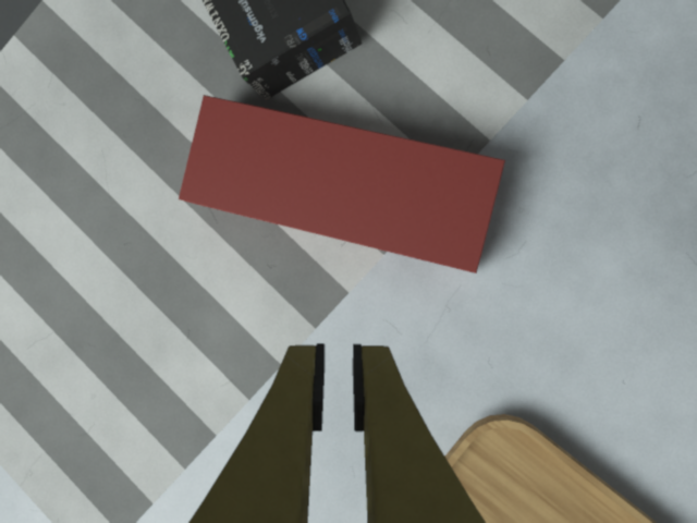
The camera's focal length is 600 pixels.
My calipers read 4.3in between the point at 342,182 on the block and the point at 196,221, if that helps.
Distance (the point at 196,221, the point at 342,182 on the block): 4.3in.
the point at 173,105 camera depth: 15.6in.
